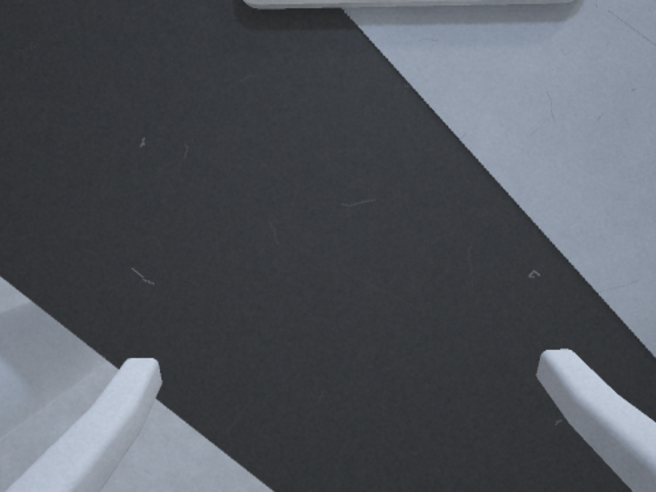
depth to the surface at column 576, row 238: 206 mm.
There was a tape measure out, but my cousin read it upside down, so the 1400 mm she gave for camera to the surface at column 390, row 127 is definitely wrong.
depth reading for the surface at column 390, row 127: 205 mm.
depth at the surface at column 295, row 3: 193 mm.
